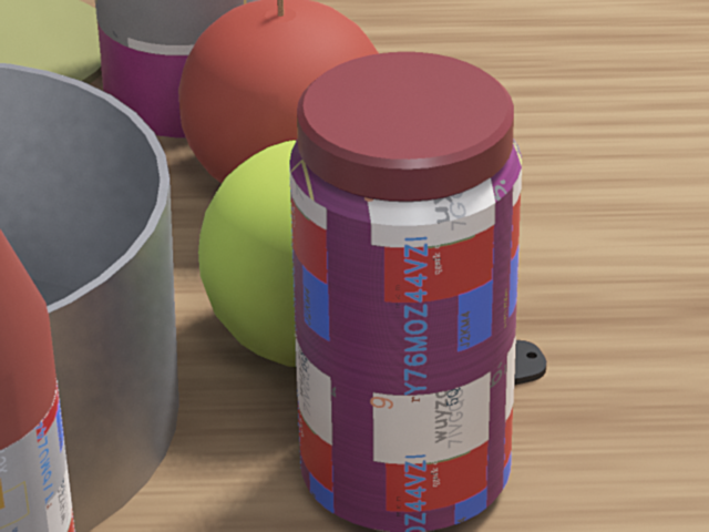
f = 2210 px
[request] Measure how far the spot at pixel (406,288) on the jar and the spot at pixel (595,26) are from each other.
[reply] 36.6 cm
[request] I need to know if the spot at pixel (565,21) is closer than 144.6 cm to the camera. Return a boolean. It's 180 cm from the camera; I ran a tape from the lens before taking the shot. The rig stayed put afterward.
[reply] false
